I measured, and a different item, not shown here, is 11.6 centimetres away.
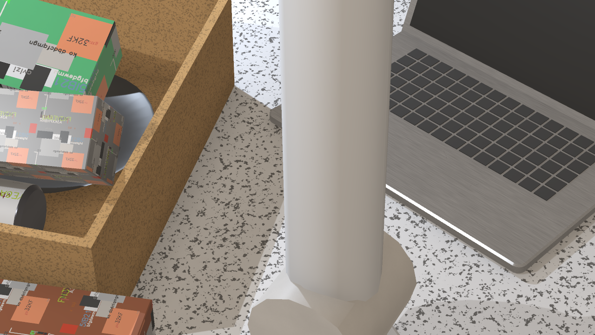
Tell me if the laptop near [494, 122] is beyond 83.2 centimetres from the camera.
Yes
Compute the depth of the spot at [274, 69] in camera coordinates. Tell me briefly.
137.3 centimetres from the camera.
